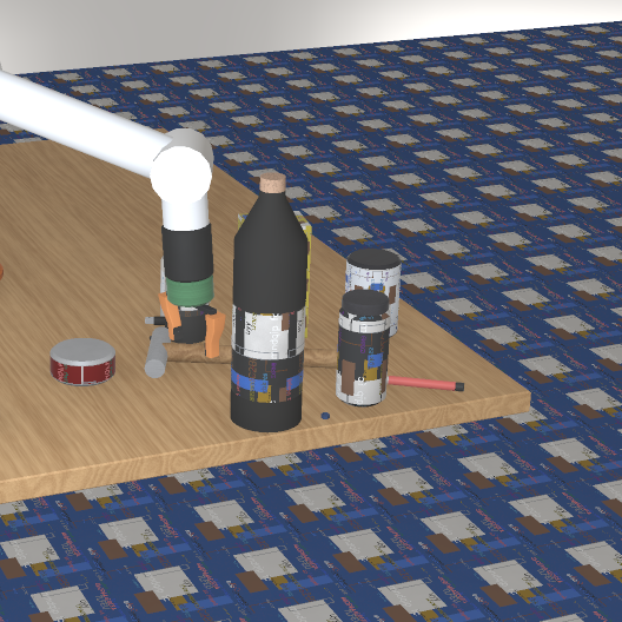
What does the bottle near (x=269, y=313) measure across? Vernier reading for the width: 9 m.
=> That 9 m doesn't fit this picture. I'd estimate 9 cm.
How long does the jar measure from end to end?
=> Somewhere around 15 cm.
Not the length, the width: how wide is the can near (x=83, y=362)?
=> About 8 cm across.
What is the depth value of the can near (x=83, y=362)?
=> It's about 218 cm away.
